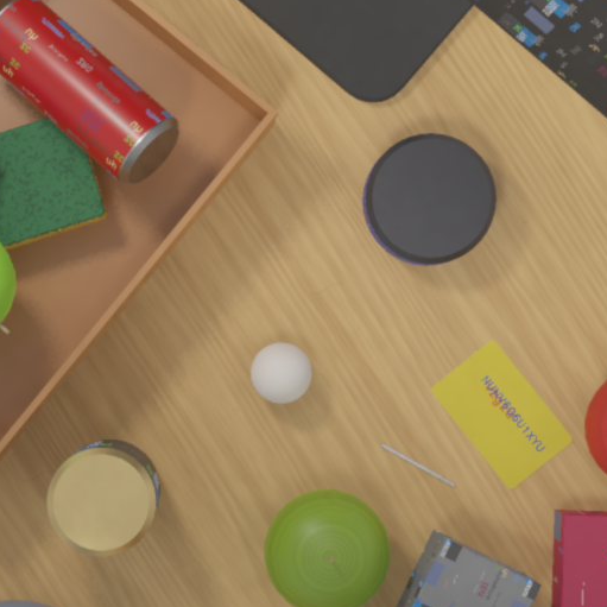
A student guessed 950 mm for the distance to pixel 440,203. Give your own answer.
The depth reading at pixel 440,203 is 1323 mm.
